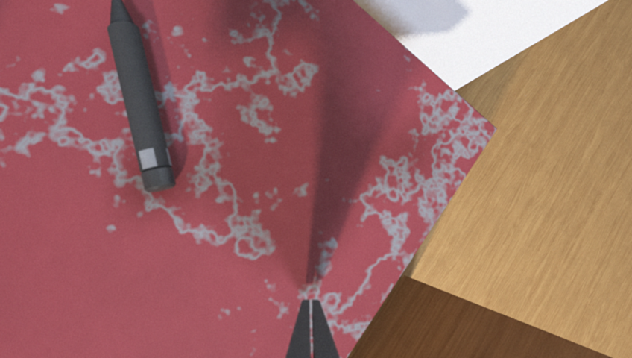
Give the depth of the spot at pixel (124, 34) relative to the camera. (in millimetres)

129 mm

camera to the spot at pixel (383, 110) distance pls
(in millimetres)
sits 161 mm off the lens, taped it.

161 mm

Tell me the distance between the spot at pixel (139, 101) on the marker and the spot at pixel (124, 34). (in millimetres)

27 mm

